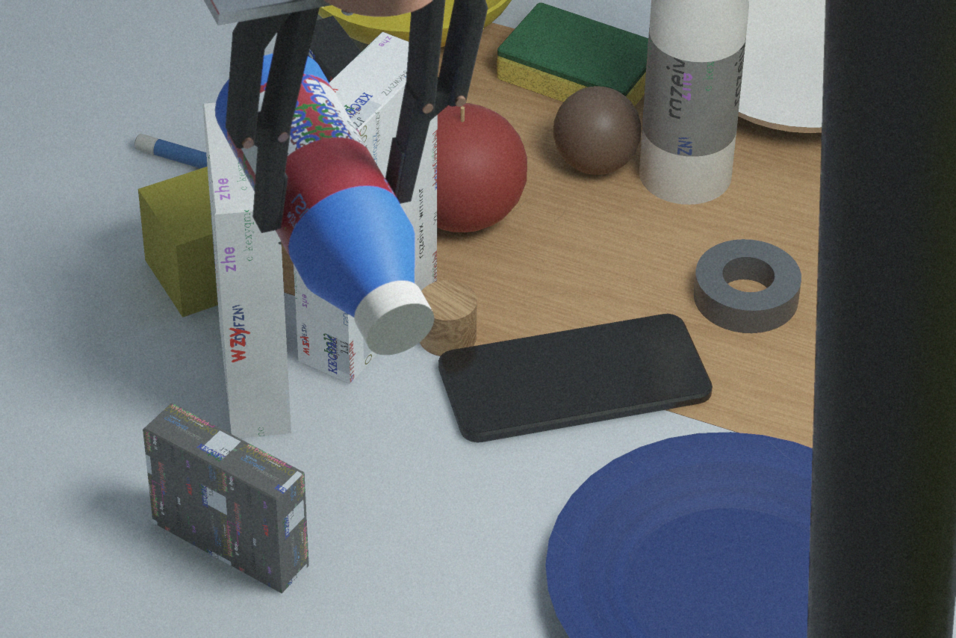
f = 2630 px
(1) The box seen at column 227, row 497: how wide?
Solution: I'd say 10 cm.
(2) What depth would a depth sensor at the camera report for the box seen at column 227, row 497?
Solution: It's about 142 cm away.
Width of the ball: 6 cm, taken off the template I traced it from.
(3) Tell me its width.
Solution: 6 cm
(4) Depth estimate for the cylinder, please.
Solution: 169 cm from the camera.
